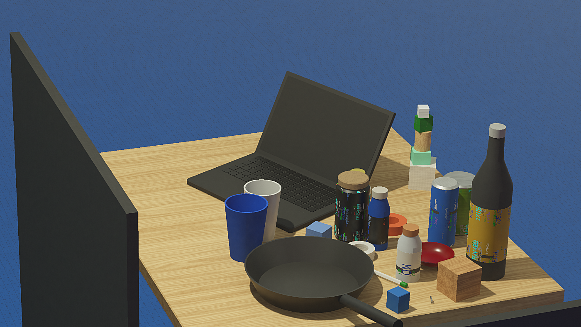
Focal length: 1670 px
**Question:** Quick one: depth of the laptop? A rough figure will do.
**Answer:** 353 centimetres

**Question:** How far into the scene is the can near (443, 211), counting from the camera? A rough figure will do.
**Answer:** 321 centimetres

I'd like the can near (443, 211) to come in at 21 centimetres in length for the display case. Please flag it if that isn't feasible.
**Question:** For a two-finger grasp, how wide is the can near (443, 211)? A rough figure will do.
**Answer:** 5 centimetres

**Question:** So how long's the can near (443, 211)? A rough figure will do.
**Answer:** 13 centimetres

